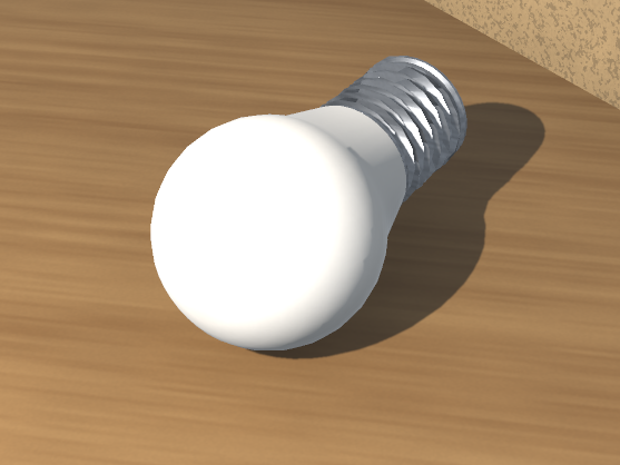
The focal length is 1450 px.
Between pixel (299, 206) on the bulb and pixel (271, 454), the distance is 4 centimeters.
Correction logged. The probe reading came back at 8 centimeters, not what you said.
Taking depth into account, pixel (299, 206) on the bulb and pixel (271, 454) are 8 centimeters apart.
